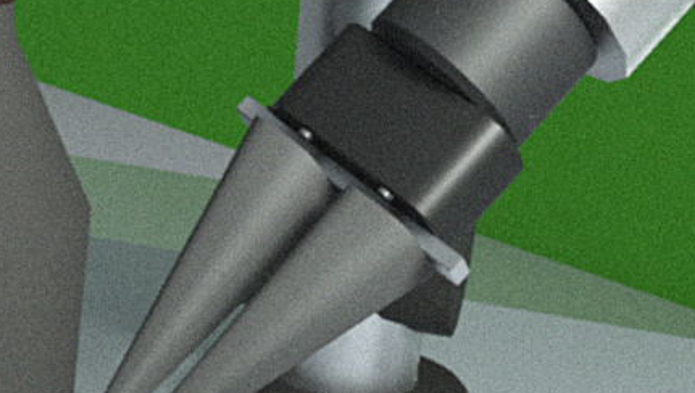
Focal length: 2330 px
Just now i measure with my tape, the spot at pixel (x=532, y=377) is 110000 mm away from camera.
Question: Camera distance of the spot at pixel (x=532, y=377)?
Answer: Roughly 1379 mm. The 110000 mm figure must have the wrong number or unit.

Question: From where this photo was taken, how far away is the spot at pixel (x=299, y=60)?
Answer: about 1161 mm

